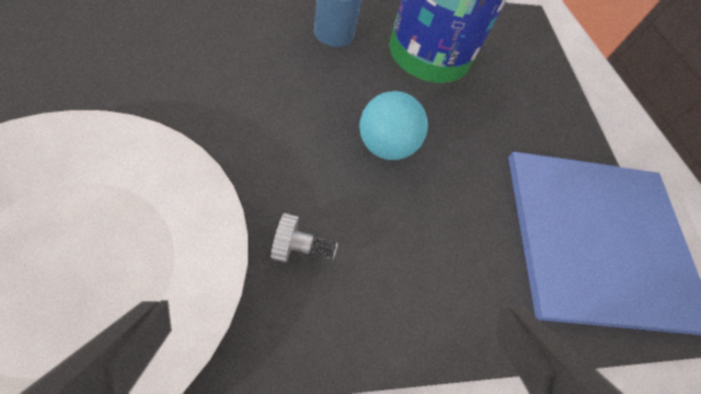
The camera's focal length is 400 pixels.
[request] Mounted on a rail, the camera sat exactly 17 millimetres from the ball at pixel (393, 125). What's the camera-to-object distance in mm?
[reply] About 219 millimetres, going by the photo. Is 17 millimetres a typo?
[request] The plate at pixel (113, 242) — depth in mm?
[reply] 196 millimetres.
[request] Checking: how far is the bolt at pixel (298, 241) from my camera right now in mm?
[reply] 199 millimetres.
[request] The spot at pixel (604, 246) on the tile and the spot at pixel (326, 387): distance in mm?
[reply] 179 millimetres.
